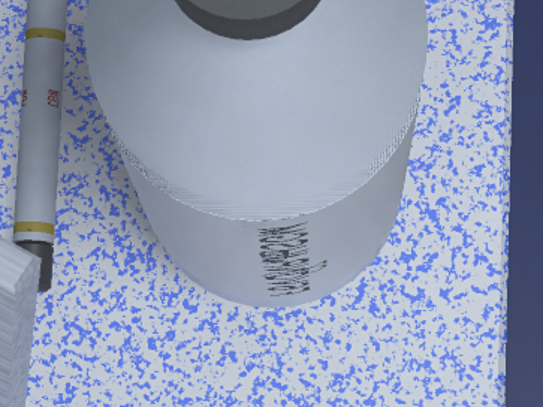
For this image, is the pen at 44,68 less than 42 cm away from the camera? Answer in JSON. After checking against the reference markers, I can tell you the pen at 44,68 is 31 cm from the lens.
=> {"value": true}
